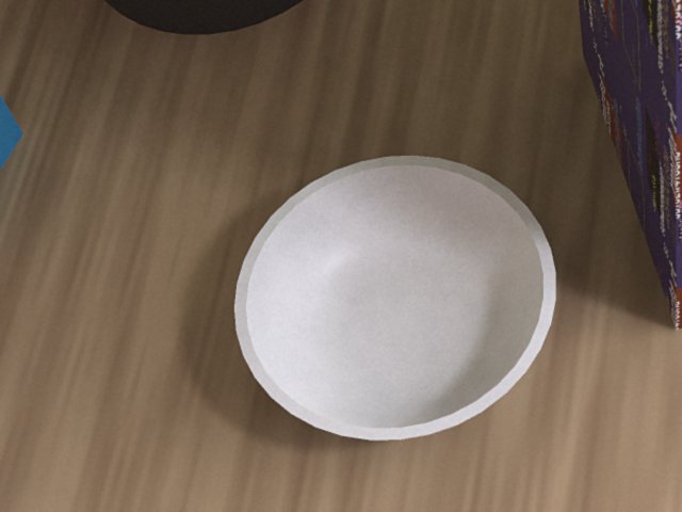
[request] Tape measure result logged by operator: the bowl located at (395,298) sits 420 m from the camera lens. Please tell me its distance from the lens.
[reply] It looks closer to 423 mm, so I'd double-check that 420 m.
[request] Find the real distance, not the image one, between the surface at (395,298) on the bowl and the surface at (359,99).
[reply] Somewhere around 68 mm.
